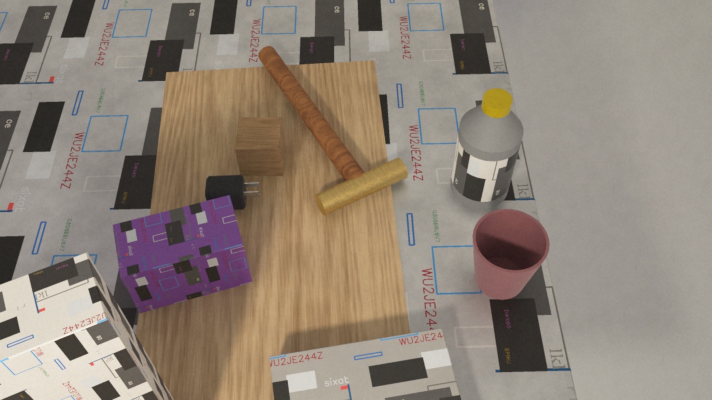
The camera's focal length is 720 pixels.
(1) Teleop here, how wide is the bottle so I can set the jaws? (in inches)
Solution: 2.6 inches
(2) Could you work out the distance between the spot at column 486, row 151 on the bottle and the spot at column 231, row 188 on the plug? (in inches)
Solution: 11.3 inches
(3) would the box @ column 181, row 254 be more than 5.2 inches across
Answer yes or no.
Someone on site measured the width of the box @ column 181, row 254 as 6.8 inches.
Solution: Yes
